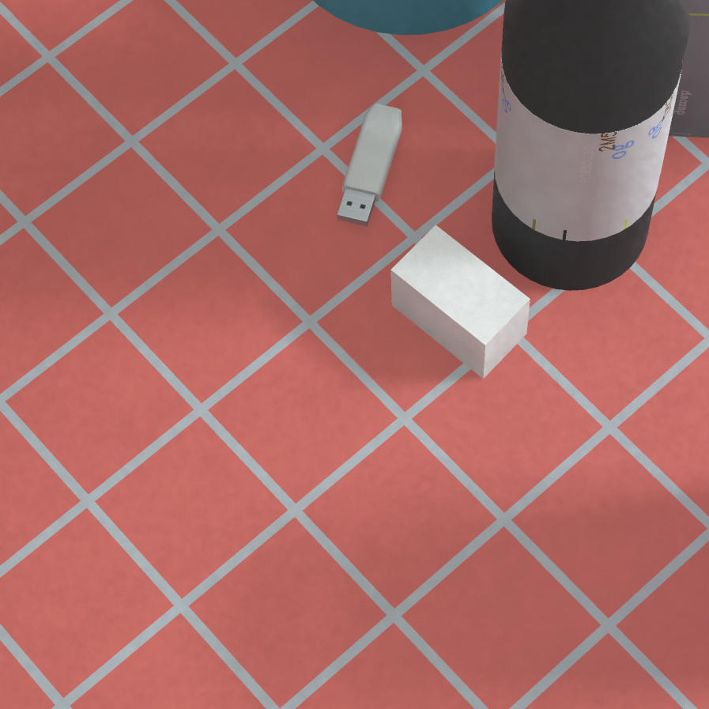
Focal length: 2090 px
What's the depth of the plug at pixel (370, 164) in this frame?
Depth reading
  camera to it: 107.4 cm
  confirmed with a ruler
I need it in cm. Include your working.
Distance: about 107.4 cm, as given
No estimate is needed, so the answer is 107.4 cm.
